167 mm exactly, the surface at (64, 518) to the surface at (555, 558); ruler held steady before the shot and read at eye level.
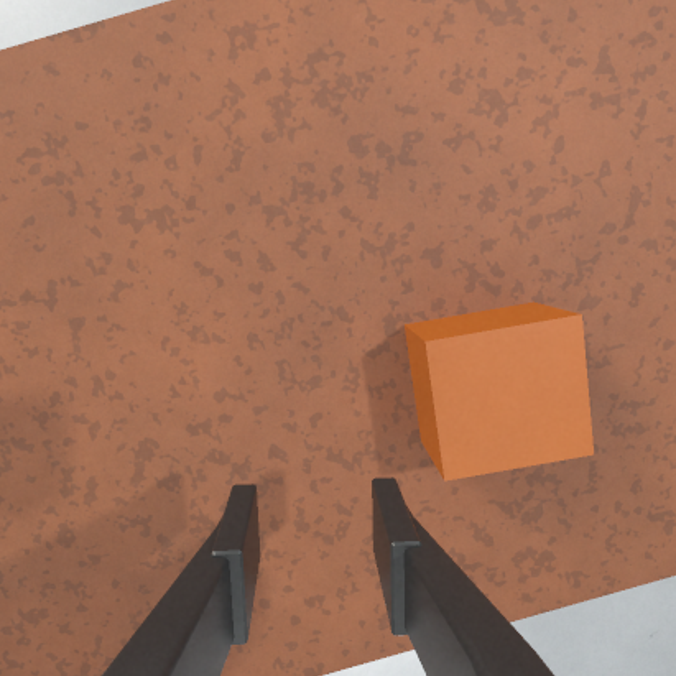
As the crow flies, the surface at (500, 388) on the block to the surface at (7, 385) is 149 mm.
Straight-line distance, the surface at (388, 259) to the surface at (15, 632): 178 mm.
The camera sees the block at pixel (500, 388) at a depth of 134 mm.
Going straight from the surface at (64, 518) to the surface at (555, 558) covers 167 mm.
